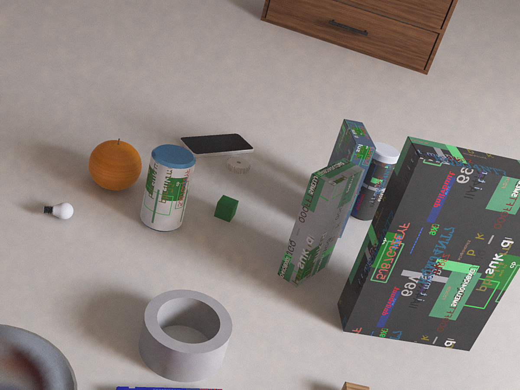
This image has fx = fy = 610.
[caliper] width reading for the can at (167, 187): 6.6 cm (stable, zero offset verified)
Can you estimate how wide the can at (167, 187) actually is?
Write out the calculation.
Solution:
Real size = 6.6 cm (as stated)
No estimate is needed, so the answer is 6.6 cm.
